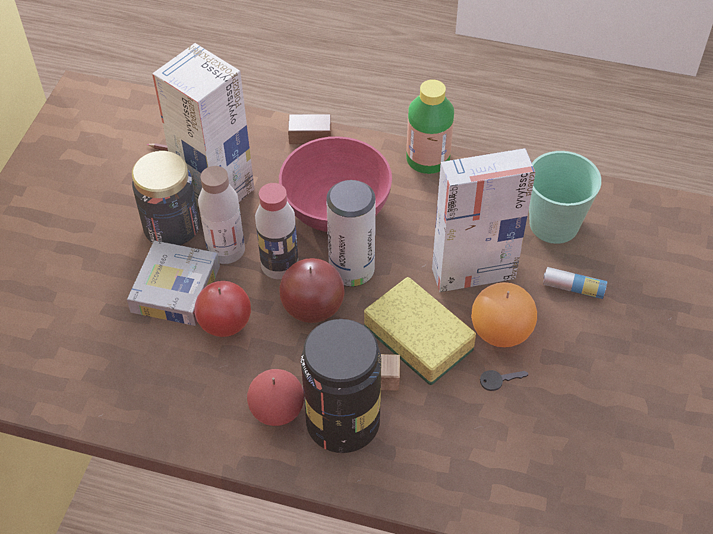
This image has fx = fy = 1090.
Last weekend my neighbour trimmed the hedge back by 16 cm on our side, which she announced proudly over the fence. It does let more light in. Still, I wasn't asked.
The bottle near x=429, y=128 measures 5.5 cm across.
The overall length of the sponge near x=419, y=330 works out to 11.2 cm.
